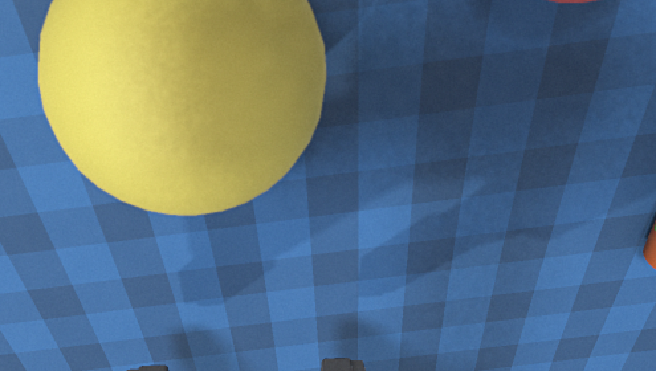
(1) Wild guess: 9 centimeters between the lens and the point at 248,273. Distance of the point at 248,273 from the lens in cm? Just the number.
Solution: 13.1
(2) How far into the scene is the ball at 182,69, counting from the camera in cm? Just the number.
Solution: 5.7
